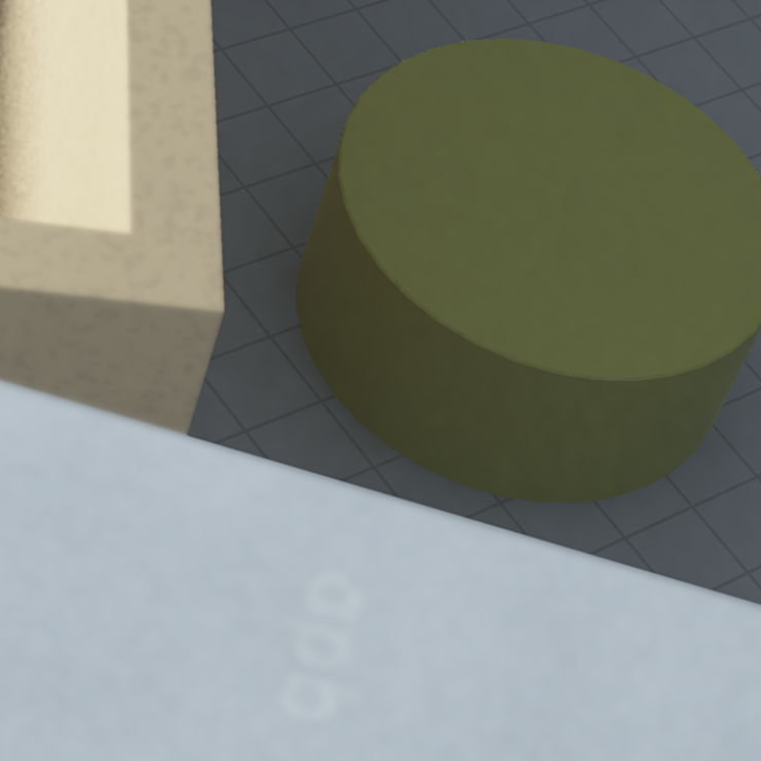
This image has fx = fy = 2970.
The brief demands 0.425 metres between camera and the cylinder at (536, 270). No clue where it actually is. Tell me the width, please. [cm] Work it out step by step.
Depth ~ 37.6 cm
Edges: (319, 199), (752, 344)
Span in pixels = sqrt((752 - 319)**2 + (344 - 199)**2) = 457 px
Real span = depth * span in pixels / focal length = 37.6 * 457 / 2970 = 5.8 cm
